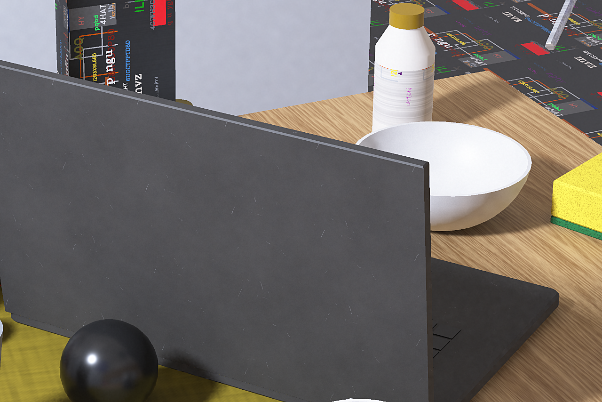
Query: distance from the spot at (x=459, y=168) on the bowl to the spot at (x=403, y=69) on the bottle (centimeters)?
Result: about 11 centimetres
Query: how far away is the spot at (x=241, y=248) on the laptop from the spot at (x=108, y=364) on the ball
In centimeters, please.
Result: about 12 centimetres
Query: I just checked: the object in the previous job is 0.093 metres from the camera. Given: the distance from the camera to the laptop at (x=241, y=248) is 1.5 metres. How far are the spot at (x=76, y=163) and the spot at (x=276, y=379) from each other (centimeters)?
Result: about 21 centimetres
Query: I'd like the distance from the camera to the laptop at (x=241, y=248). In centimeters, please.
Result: 150 centimetres
